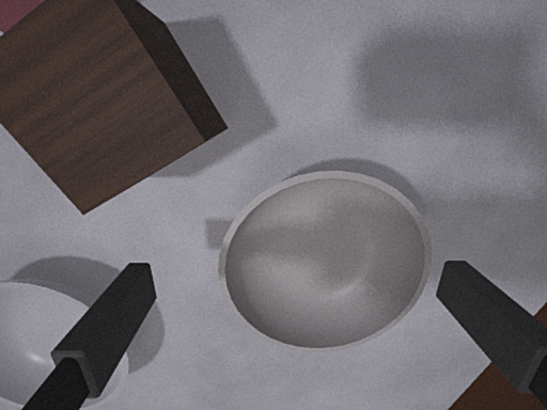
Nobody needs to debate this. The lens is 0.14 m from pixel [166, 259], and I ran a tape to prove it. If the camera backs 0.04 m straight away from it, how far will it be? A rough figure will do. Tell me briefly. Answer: That comes to 0.18 m.
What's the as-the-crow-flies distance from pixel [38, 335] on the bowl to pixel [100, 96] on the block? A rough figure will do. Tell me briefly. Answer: I get 0.16 m.
